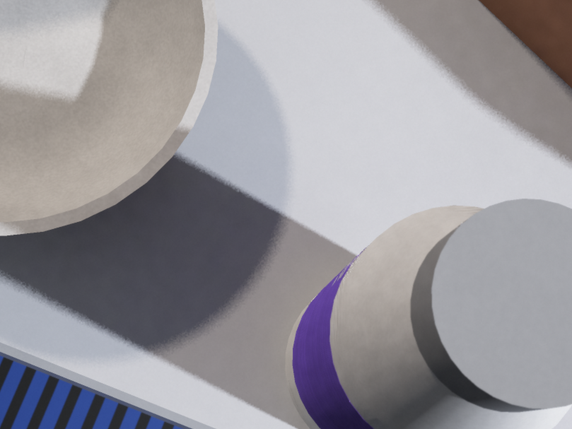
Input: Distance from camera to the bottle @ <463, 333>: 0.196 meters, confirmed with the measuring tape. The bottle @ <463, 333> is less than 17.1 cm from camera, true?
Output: No.
